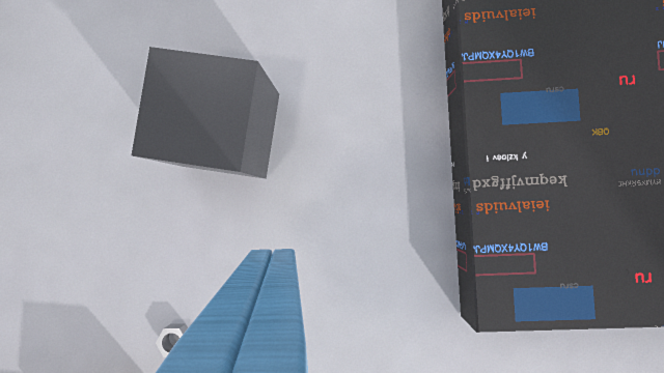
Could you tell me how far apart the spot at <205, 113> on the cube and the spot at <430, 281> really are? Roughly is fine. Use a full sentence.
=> Taking depth into account, the spot at <205, 113> on the cube and the spot at <430, 281> are 12cm apart.
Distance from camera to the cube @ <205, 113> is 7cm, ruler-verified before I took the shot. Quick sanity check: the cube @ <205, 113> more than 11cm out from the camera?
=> no
